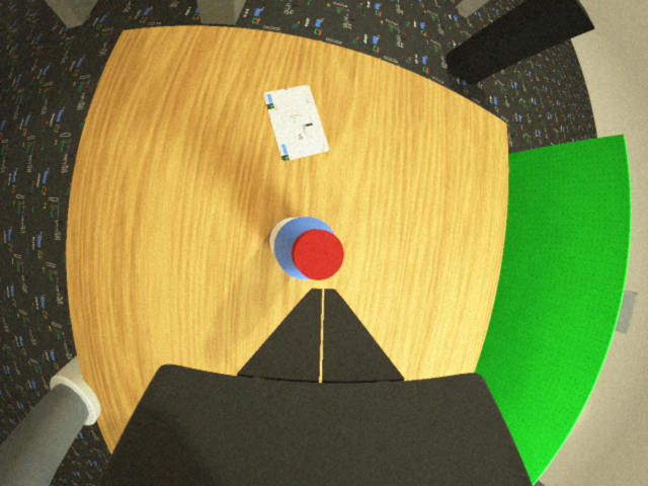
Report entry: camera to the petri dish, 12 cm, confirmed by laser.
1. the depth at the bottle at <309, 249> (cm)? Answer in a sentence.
Measured from the camera, the bottle at <309, 249> is 14.8 cm away.
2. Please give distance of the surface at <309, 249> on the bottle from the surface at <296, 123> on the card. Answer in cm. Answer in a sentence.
As the crow flies, the surface at <309, 249> on the bottle to the surface at <296, 123> on the card is 18 cm.
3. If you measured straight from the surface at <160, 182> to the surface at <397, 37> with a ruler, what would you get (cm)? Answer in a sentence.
From the surface at <160, 182> to the surface at <397, 37> it is 160.7 cm.
